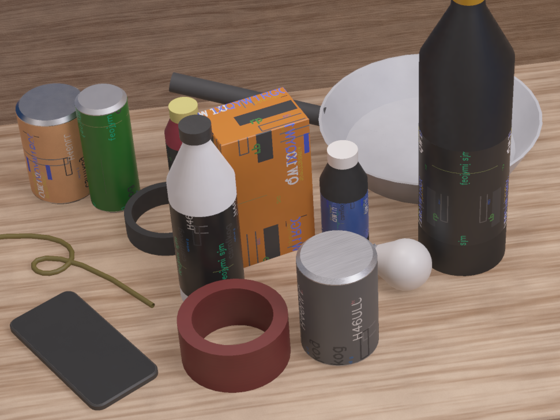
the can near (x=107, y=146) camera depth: 158 cm
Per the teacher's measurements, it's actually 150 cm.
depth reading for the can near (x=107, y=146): 150 cm
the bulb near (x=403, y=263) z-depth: 141 cm
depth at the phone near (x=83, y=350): 140 cm
